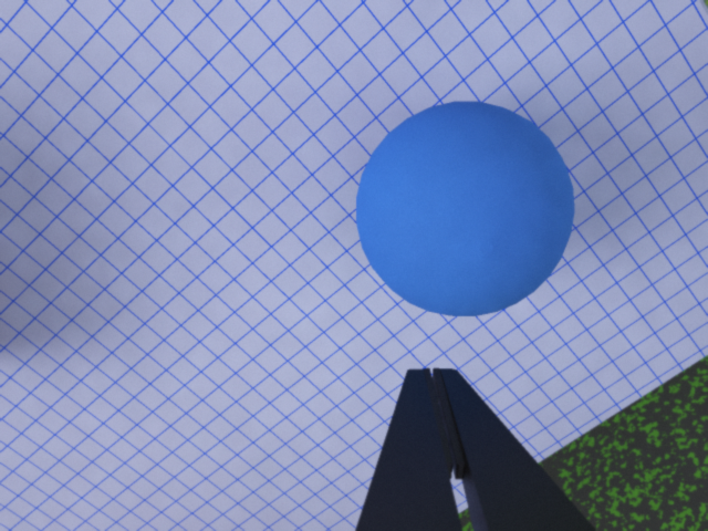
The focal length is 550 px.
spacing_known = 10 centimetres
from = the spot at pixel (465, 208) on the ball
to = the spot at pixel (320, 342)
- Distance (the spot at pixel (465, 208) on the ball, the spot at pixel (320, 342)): 10 centimetres.
